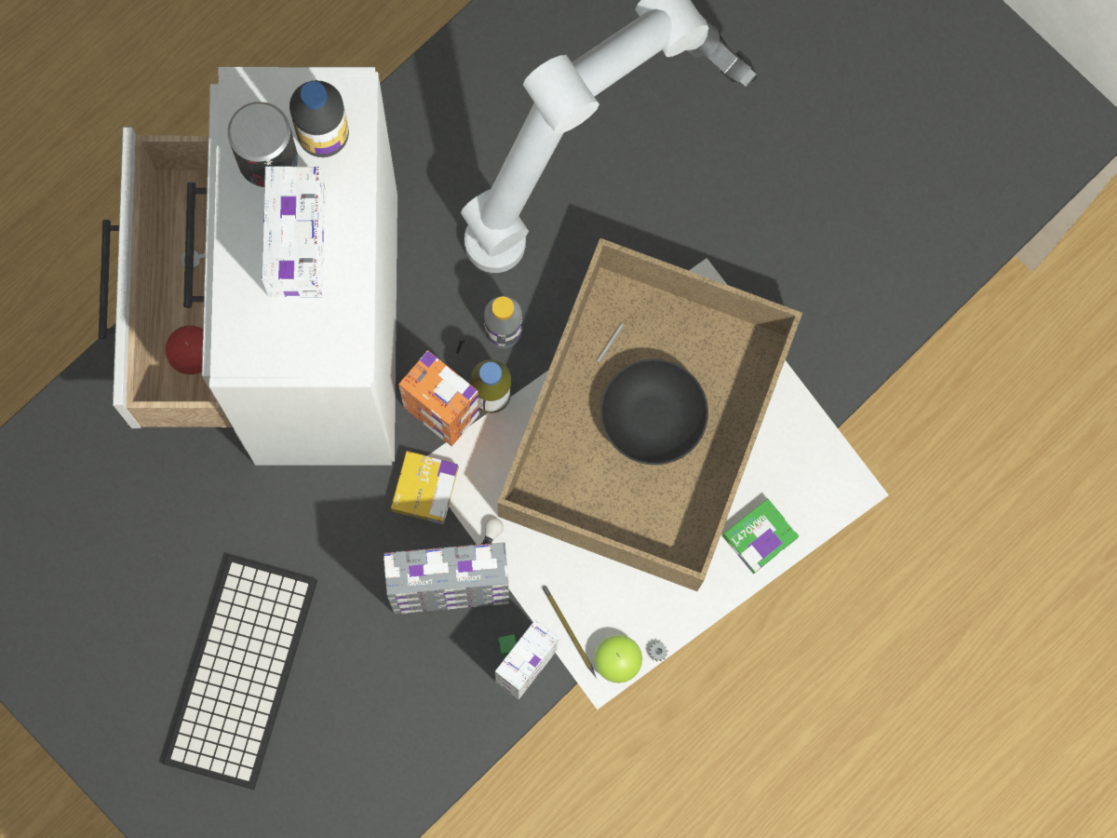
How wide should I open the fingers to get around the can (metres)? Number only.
0.07
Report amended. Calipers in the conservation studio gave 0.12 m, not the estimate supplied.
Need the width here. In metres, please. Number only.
0.12
